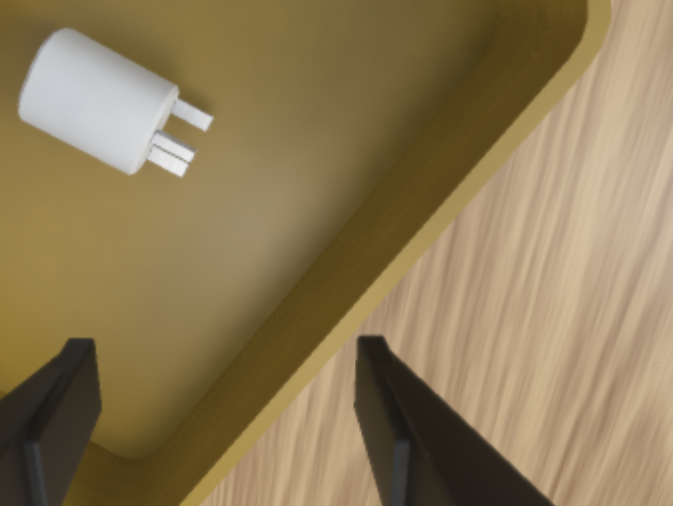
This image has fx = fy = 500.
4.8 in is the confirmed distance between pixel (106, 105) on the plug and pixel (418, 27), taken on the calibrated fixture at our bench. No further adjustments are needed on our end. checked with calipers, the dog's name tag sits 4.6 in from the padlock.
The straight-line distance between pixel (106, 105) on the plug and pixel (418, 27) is 4.8 in.
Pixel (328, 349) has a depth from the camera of 7.1 in.
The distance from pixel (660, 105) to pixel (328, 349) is 6.8 in.
